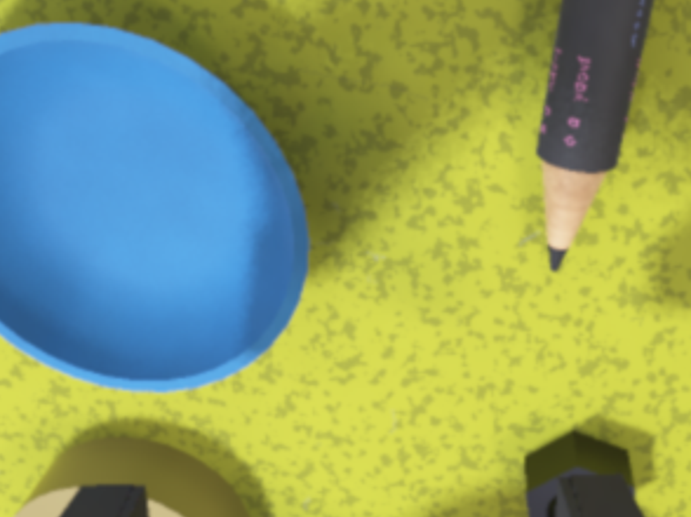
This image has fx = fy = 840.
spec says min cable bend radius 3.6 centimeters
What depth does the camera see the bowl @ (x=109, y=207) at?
about 19.2 centimeters
